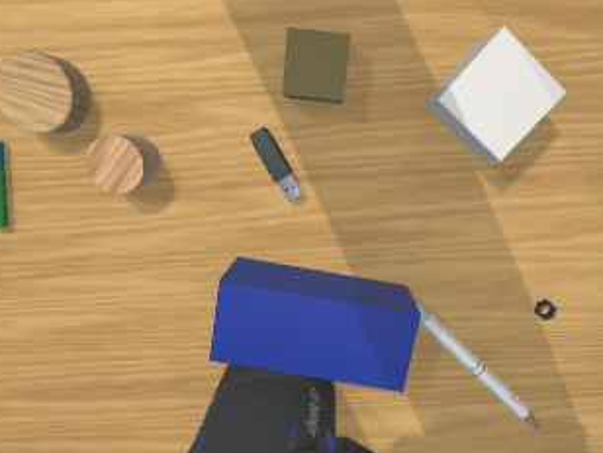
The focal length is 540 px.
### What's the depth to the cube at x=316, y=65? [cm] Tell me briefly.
The camera depth at the cube at x=316, y=65 is 25.3 centimetres.

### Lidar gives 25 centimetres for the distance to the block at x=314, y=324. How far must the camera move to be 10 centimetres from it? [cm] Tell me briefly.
That would be 15 centimetres.

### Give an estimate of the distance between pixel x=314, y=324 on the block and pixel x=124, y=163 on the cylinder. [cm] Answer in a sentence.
The Euclidean distance from pixel x=314, y=324 on the block to pixel x=124, y=163 on the cylinder measures 11.7 centimetres.

